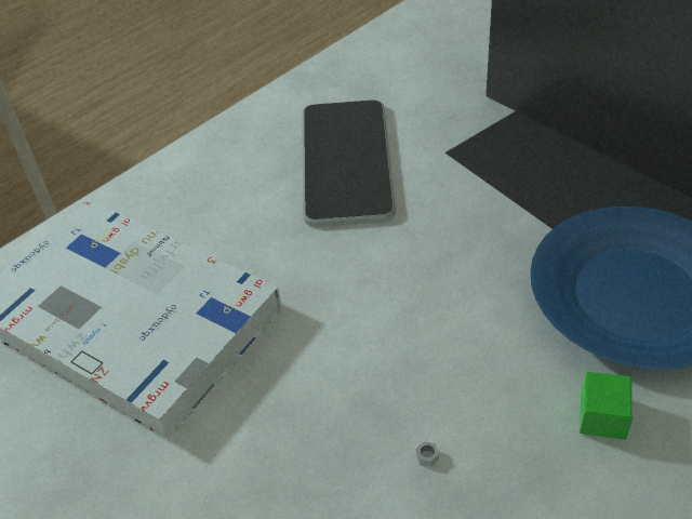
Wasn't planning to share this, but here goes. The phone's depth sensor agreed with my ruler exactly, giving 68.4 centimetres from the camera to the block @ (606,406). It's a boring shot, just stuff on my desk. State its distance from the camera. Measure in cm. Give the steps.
Distance from the camera ≈ 68.4 cm (from the question)
There's nothing to calculate: the depth is 68.4 cm.
